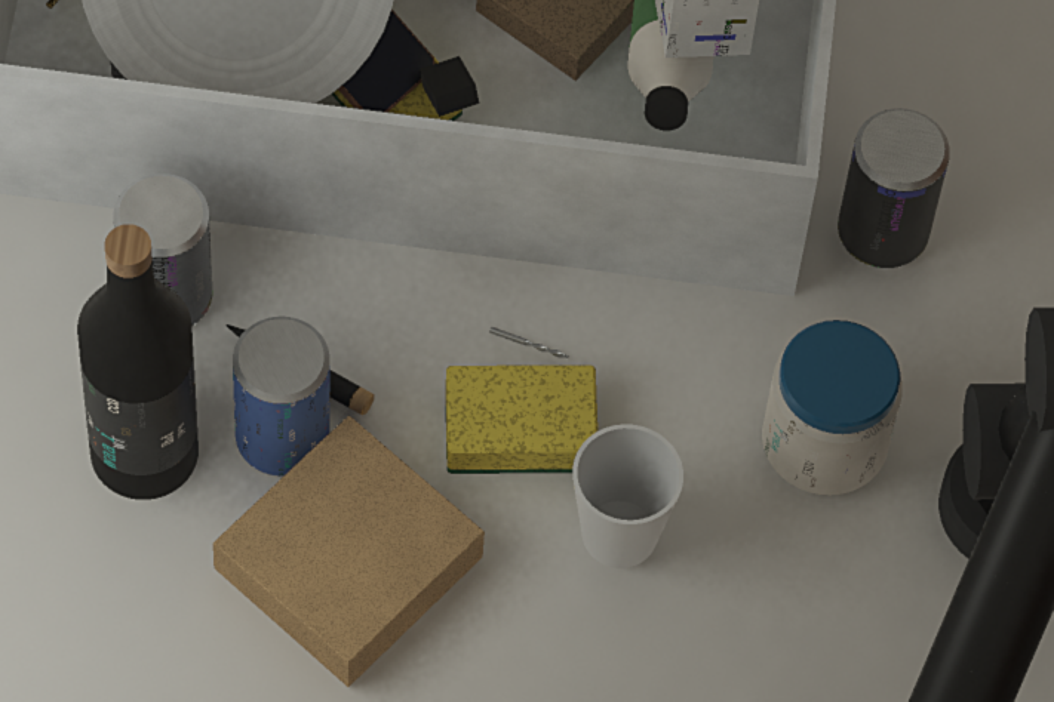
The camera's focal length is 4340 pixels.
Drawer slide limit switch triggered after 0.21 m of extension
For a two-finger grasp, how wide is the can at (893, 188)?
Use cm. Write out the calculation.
Depth ~ 302.1 cm
Edge pixels: (847, 177), (938, 199)
Apparent span = sqrt((938 - 847)**2 + (199 - 177)**2) = 94 px
Physical span = depth * apparent span / focal length = 302.1 * 94 / 4340 = 6.5 cm
